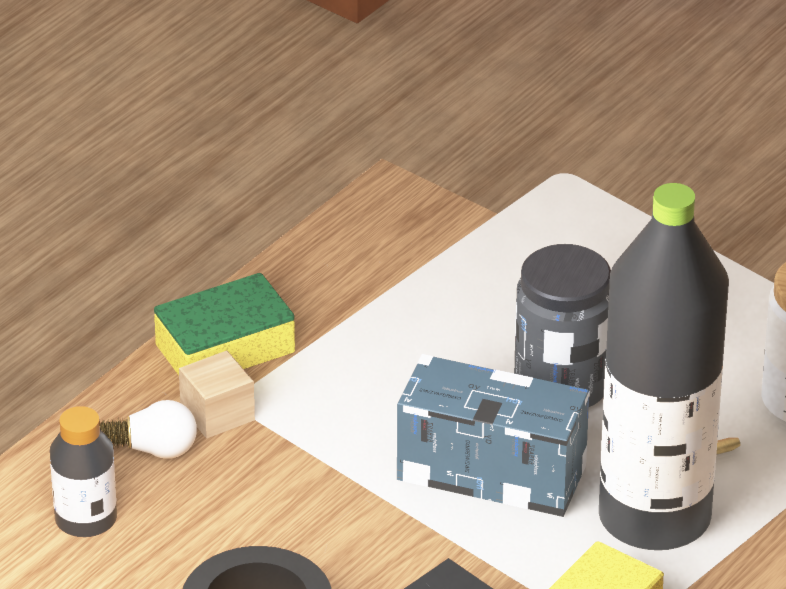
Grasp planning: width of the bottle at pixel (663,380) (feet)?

Around 0.3 feet

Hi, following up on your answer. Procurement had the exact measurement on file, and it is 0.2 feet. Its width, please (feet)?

0.2 feet

